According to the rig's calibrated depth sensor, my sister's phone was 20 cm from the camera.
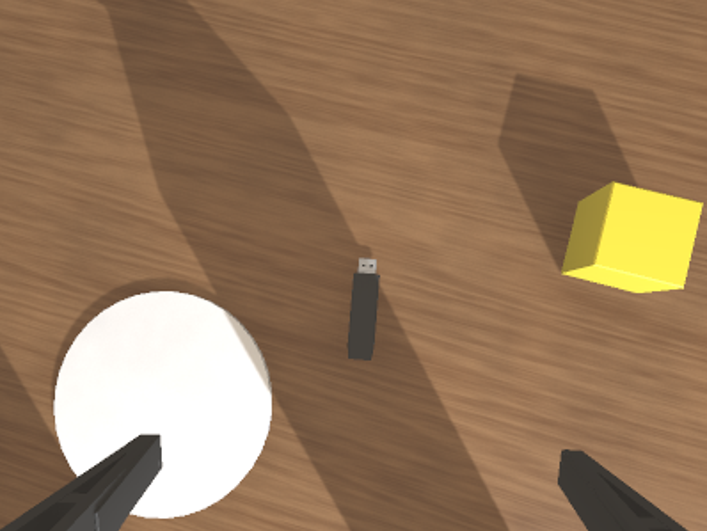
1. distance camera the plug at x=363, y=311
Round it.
22 cm
